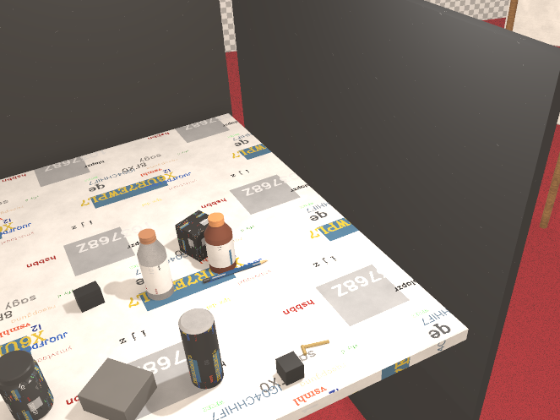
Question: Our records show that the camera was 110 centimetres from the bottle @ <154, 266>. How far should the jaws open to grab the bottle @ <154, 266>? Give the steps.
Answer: Distance from the camera = 110.0 cm (given)
Edges: (140, 267), (167, 260)
Apparent span = sqrt((167 - 140)**2 + (267 - 260)**2) = 28 px
Focal length ~ 590 px
Physical span = distance from the camera * apparent span / focal length = 110.0 * 28 / 590 = 5.2 cm
